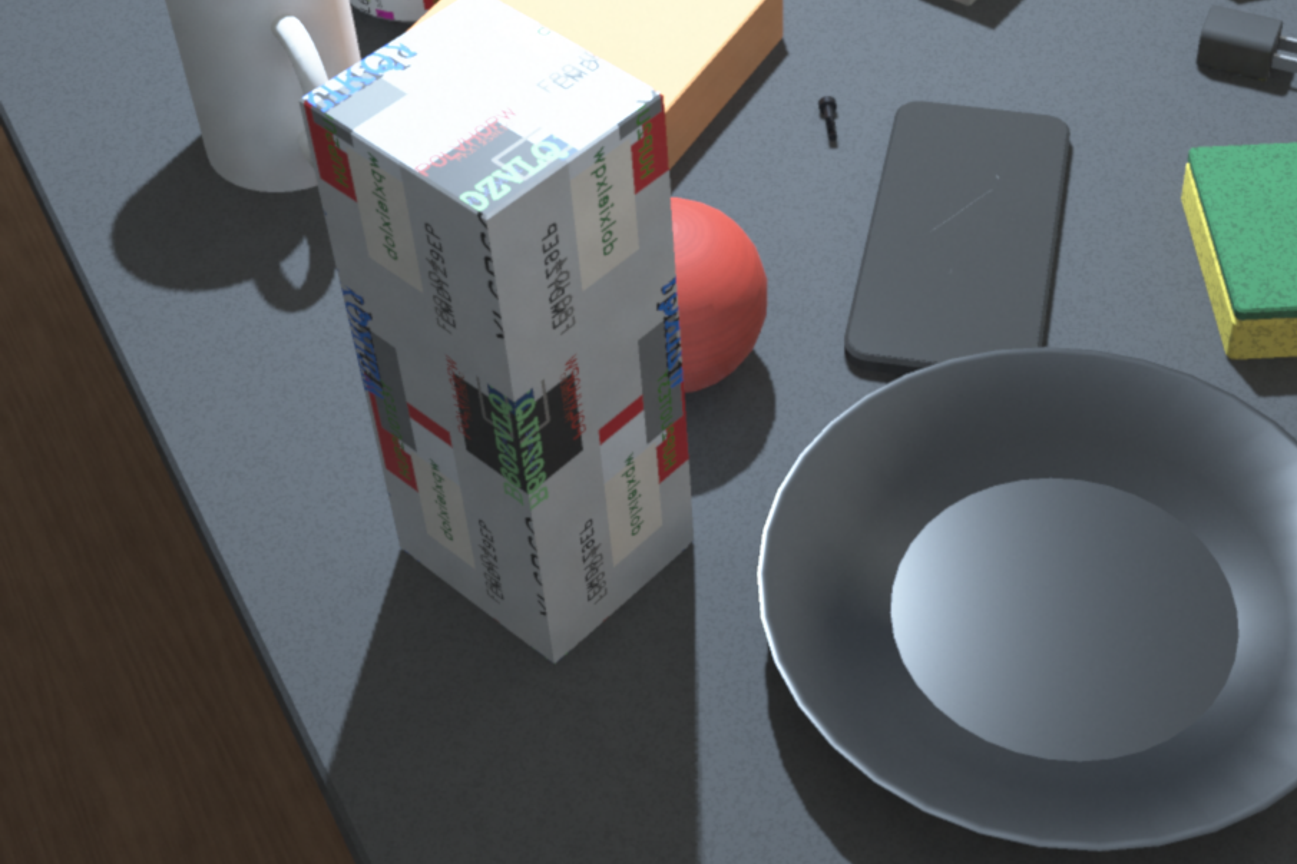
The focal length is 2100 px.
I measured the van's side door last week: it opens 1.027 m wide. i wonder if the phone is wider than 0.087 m Nope
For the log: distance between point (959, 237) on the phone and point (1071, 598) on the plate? 0.169 m
